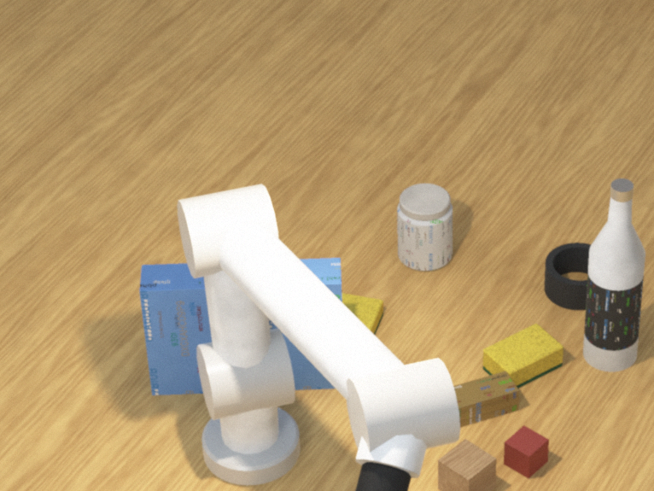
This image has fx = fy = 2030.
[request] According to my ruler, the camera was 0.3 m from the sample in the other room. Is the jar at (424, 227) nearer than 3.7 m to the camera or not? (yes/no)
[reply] yes
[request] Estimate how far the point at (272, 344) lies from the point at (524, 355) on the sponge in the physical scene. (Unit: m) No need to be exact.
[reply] 0.4 m
